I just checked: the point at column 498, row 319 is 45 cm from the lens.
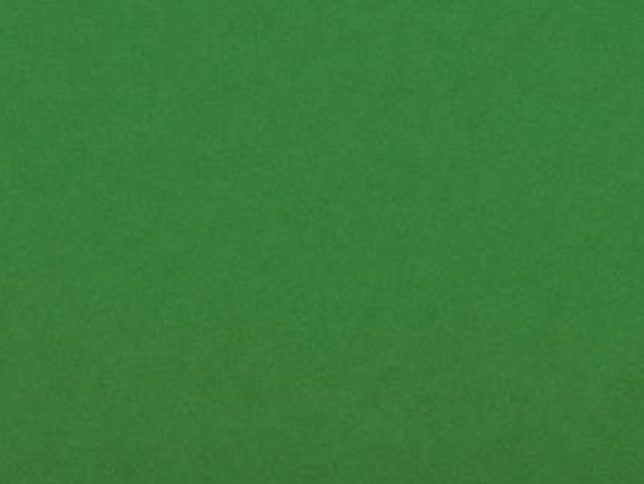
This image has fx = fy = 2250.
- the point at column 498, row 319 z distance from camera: 45 cm
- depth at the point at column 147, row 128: 43 cm
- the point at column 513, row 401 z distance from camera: 45 cm
